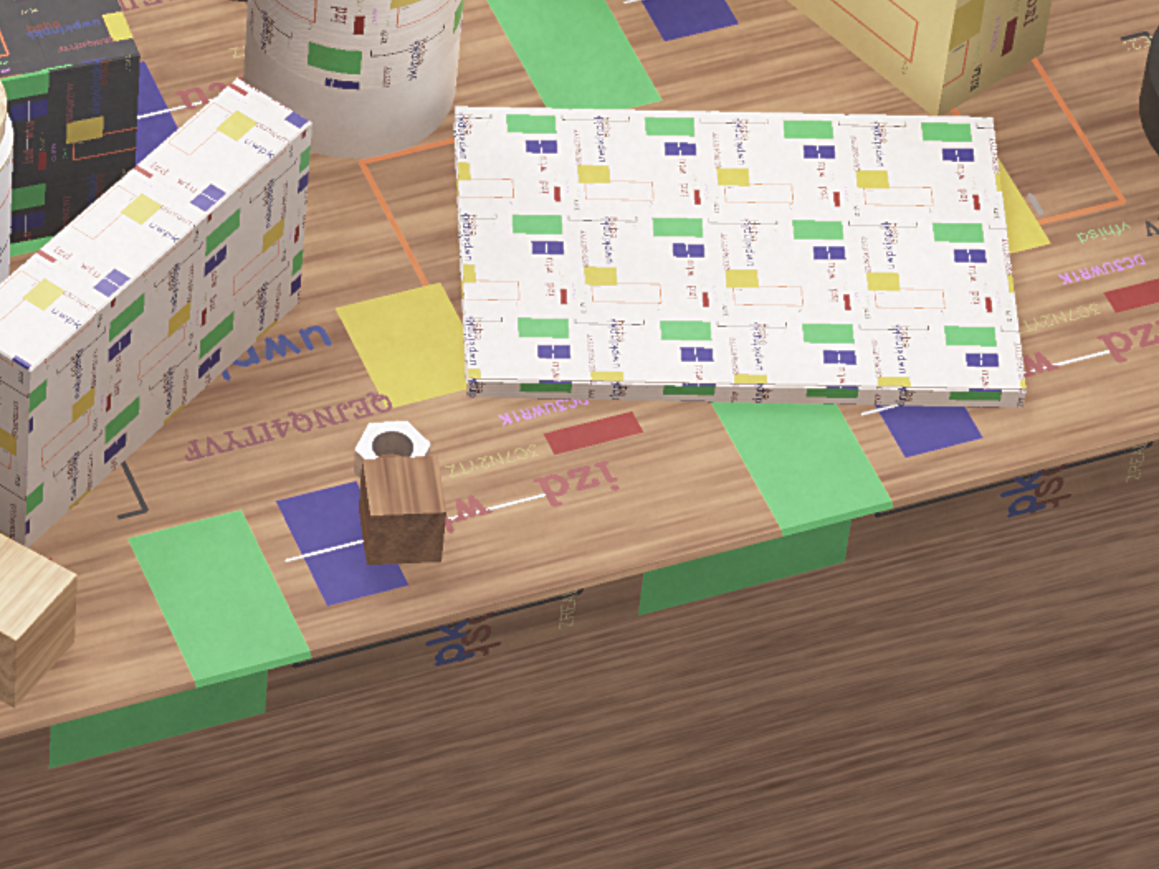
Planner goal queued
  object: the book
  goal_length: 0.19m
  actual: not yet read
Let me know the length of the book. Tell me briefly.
About 0.22m, I think.

